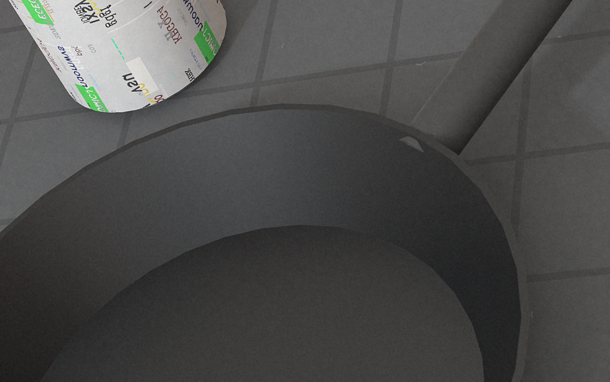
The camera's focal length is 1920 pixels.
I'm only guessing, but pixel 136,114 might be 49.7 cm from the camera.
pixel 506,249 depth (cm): 65.5
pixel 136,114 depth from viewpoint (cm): 83.1
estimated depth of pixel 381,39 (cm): 80.8
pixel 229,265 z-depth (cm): 74.9
